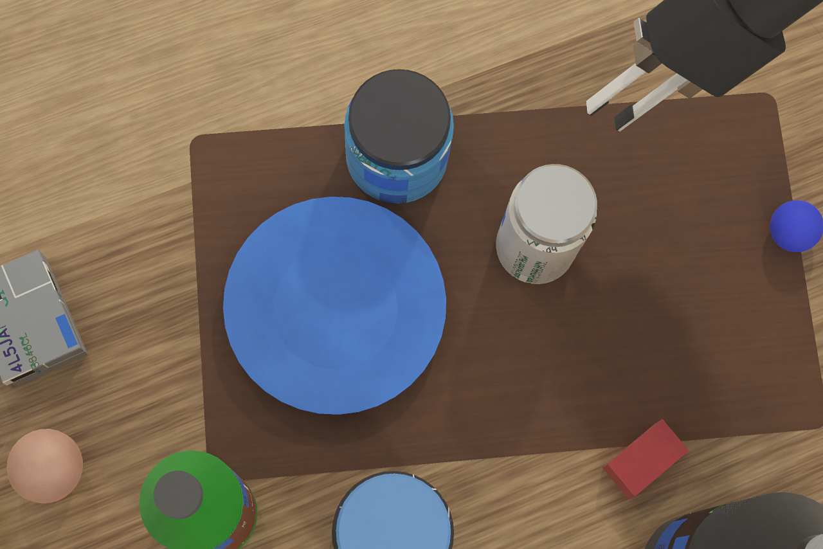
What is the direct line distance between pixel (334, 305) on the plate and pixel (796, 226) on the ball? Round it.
around 38 cm
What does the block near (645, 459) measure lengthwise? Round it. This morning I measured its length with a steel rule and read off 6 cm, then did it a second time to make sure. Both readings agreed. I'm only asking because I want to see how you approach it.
6 cm
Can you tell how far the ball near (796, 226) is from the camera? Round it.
around 107 cm
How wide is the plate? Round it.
around 18 cm
